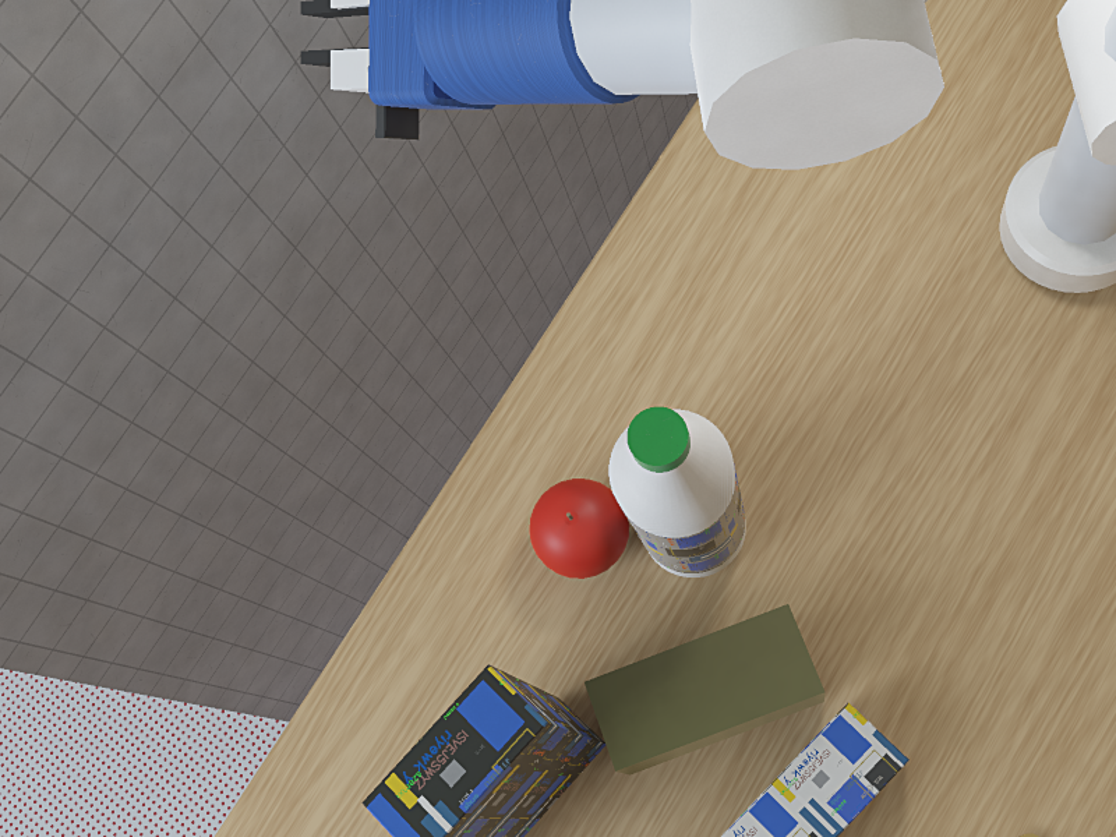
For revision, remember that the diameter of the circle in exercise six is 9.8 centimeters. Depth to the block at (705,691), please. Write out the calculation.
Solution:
Real span: about 12.4 cm
Edge pixels: (601, 730), (807, 652)
Apparent span = sqrt((807 - 601)^2 + (730 - 652)^2) = 220 px
Focal length: about 1290 px
Depth = focal length * real span / apparent span = 1290 * 12.4 / 220 = 72.7 cm
